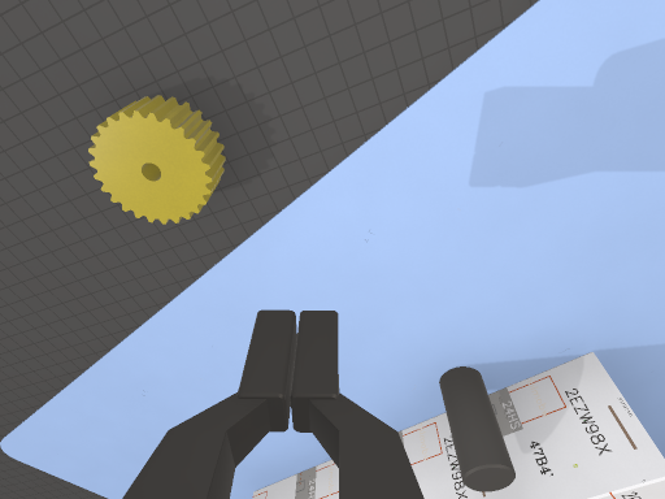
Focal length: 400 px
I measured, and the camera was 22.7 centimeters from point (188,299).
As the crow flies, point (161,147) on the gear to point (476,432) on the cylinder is 20.8 centimeters.
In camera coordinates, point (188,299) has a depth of 22.7 centimeters.
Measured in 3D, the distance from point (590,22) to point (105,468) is 42.7 centimeters.
